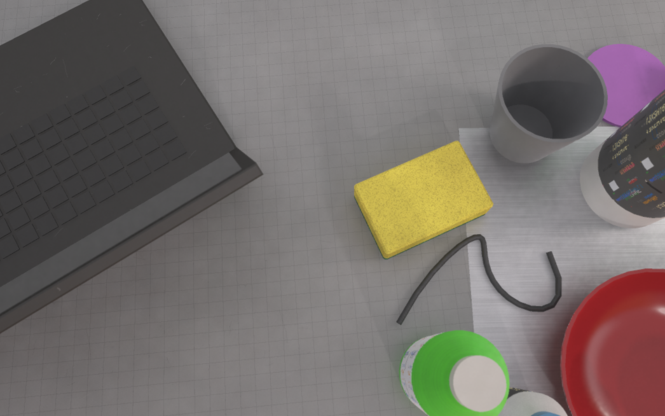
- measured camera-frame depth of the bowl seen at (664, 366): 457 mm
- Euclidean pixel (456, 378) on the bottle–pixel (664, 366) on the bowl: 272 mm
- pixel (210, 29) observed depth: 568 mm
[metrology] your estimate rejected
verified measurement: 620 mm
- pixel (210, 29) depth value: 620 mm
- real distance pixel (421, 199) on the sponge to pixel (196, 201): 251 mm
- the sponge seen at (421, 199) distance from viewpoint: 520 mm
